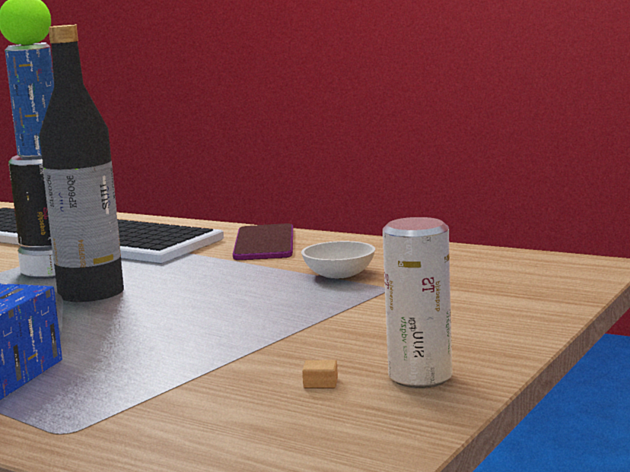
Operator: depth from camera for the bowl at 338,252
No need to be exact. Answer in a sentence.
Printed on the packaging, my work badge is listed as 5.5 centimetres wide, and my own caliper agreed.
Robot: The camera is 123 centimetres from the bowl at 338,252.
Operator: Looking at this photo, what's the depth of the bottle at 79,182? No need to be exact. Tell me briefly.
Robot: 111 centimetres, roughly.
